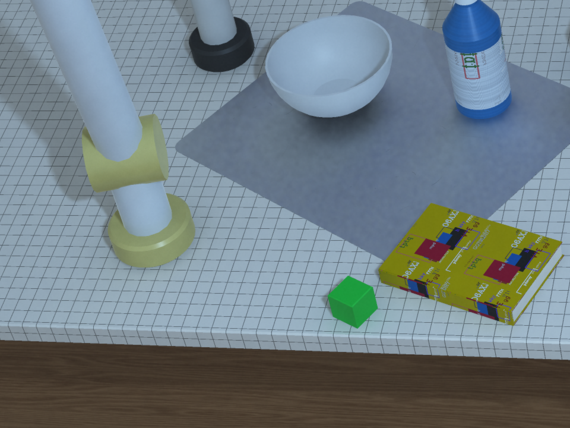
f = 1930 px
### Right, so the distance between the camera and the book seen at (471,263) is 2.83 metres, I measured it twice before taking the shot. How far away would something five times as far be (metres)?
It works out to 14.15 metres.

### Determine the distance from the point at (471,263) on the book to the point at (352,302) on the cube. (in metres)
0.19 metres

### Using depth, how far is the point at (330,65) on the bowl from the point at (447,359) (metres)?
I get 0.85 metres.

